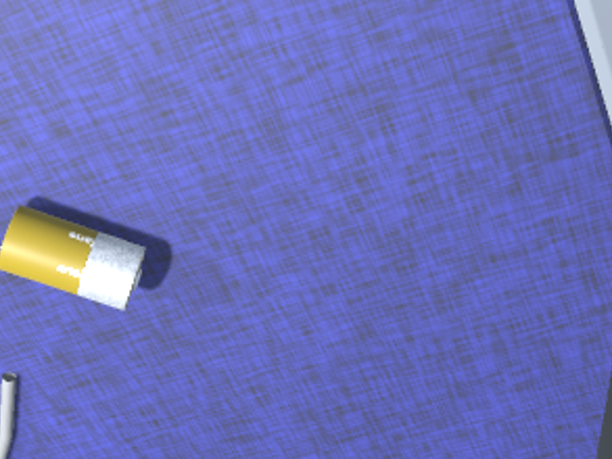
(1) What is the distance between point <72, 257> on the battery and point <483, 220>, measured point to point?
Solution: Close to 15.6 centimeters.
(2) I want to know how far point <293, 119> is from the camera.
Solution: About 43 centimeters.
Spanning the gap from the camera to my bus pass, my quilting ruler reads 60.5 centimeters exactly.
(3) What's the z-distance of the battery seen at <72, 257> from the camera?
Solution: It's 44.3 centimeters away.
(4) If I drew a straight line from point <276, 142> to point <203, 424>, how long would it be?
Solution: Around 14.5 centimeters, point to point.
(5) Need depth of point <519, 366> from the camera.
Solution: Looks like 47.9 centimeters.
